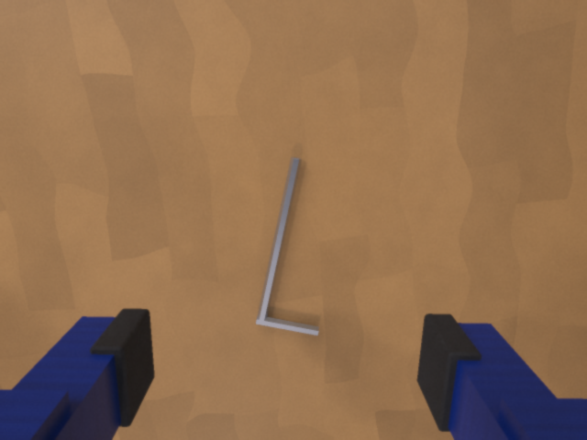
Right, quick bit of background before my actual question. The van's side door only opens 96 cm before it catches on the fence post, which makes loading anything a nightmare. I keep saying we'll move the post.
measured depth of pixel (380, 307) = 17 cm
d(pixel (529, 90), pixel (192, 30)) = 12 cm
